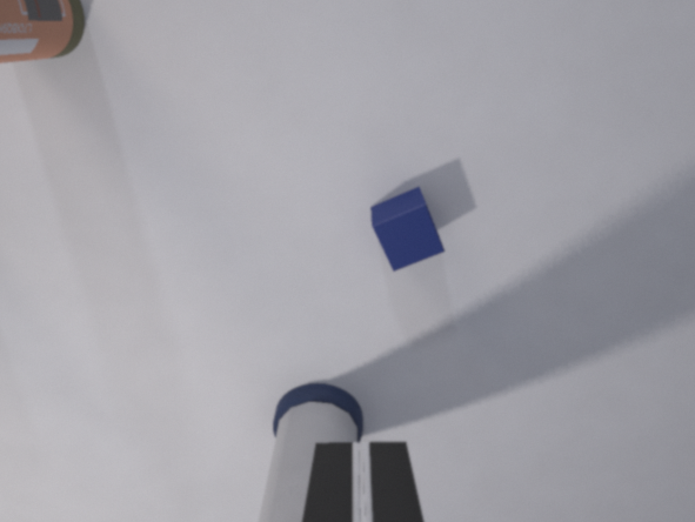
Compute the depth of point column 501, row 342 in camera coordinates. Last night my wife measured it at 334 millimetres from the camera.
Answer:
334 millimetres.
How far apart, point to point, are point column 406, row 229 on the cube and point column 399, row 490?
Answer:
~195 millimetres.
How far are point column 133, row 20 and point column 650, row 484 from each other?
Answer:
~515 millimetres.
